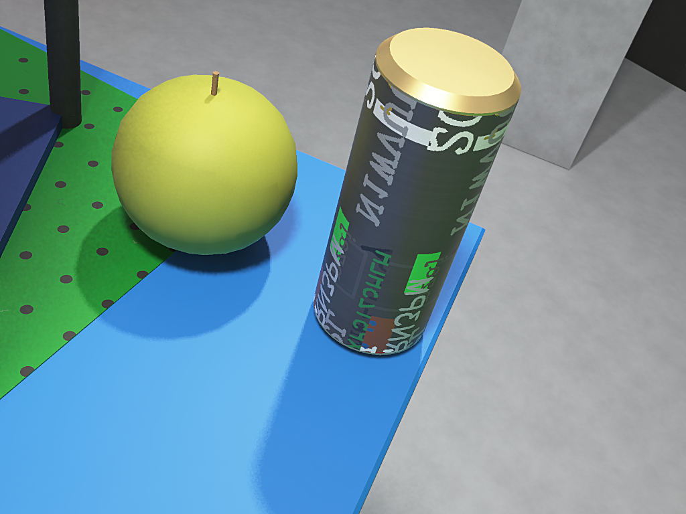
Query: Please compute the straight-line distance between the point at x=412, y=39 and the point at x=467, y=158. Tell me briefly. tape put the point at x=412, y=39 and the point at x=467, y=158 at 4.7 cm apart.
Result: Straight line: 4.7 cm.
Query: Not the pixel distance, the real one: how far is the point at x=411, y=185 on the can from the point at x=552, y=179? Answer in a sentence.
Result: It comes to 189.2 cm.
